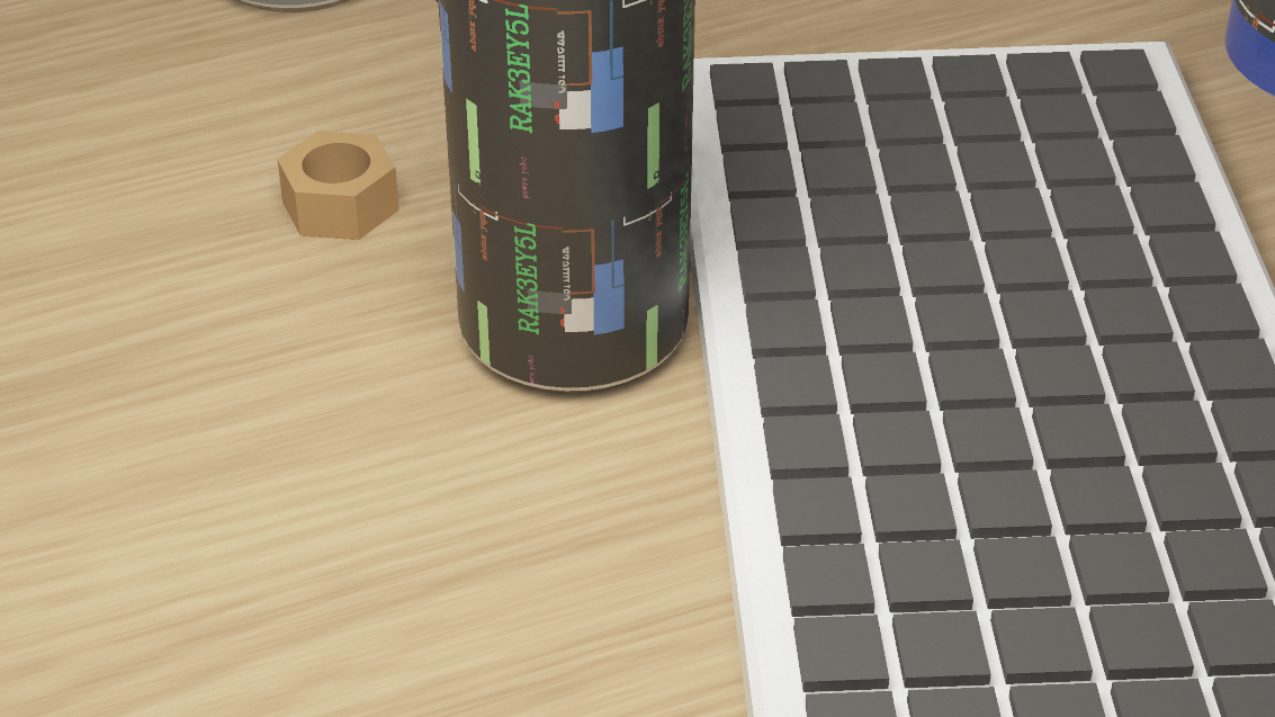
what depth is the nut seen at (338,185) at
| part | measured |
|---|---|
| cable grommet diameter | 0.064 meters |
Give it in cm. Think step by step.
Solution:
Physical span ≈ 2.8 cm
Opposite edges: (282, 189), (396, 180)
Apparent span = √((396 - 282)² + (189 - 180)²) = 114 px
Focal length ≈ 2290 px
Depth = focal length × physical span / apparent span = 2290 × 2.8 / 114 = 56.2 cm
